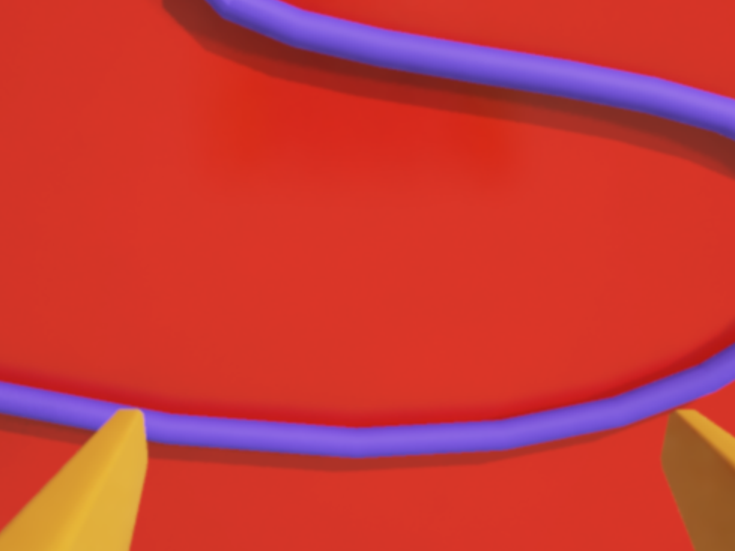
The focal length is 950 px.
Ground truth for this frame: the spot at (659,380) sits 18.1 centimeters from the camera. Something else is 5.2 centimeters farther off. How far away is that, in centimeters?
23.3

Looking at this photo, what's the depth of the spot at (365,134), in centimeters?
16.4

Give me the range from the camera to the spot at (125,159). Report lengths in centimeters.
16.3

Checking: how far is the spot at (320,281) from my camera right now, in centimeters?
17.3

